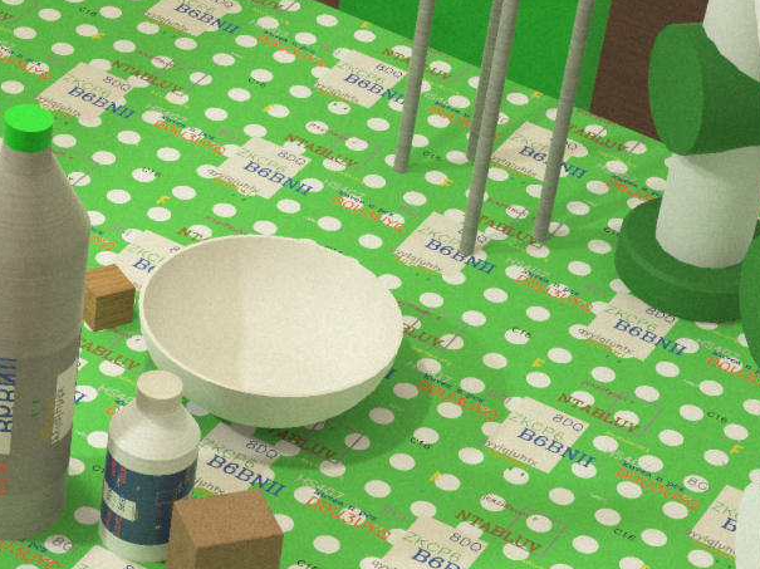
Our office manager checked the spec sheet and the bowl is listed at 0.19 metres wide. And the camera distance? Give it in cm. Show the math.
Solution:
Physical size = 19.0 cm, as given
Opposite edges: (141, 331), (402, 331)
Size in pixels = 402 - 141 = 261 px
Focal length ≈ 3210 px
Depth = focal length × physical size / size in pixels = 3210 × 19.0 / 261 = 233.7 cm
